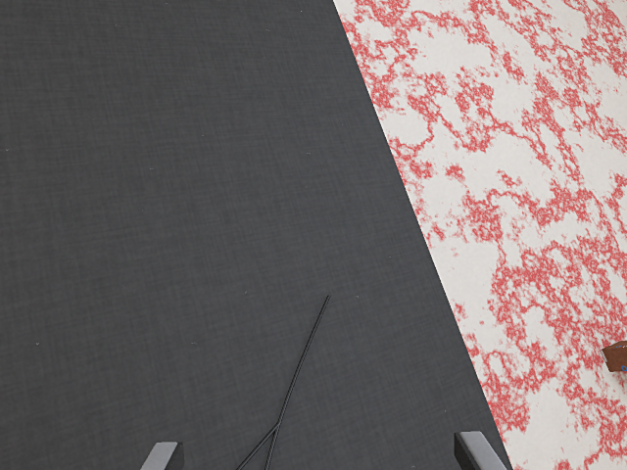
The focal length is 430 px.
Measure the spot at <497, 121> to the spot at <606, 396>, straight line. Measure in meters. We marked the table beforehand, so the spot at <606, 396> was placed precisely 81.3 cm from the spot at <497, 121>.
0.813 meters
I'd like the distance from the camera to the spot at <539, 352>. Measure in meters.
1.078 meters
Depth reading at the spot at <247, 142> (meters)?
0.302 meters
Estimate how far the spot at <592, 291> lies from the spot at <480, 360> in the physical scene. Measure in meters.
0.478 meters
